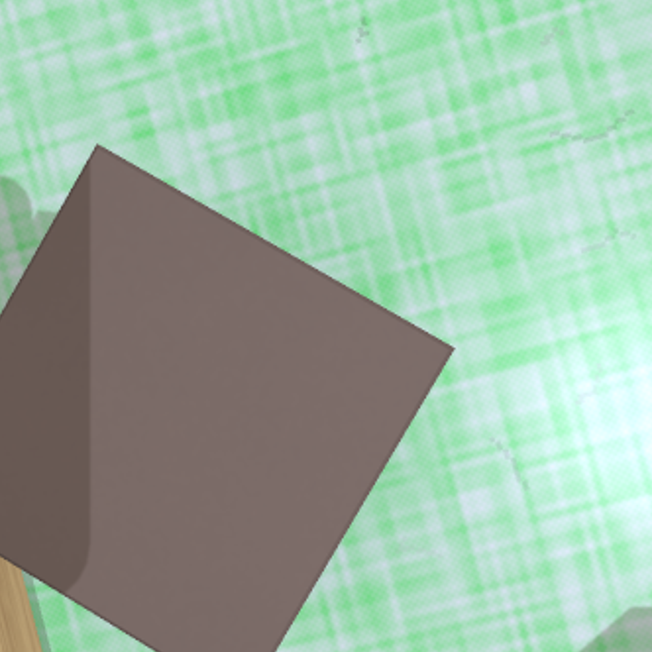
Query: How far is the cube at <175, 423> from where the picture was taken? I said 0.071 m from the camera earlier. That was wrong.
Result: 0.066 m
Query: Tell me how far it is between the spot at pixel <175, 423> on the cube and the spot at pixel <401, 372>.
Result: 0.019 m
